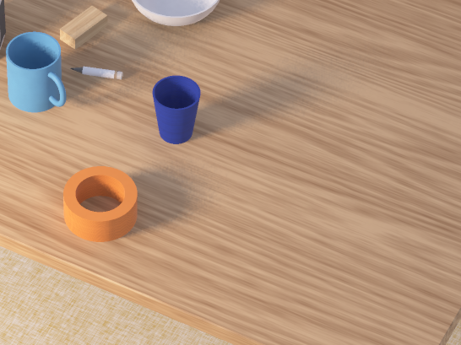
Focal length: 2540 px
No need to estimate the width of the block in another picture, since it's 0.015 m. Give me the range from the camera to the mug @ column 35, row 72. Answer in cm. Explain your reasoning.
Actual span ≈ 8.4 cm
Endpoints: (8, 74), (61, 69)
Span in pixels = √((61 − 8)² + (74 − 69)²) = 53 px
Depth = focal length × actual span ÷ span in pixels = 2540 × 8.4 ÷ 53 = 402.6 cm
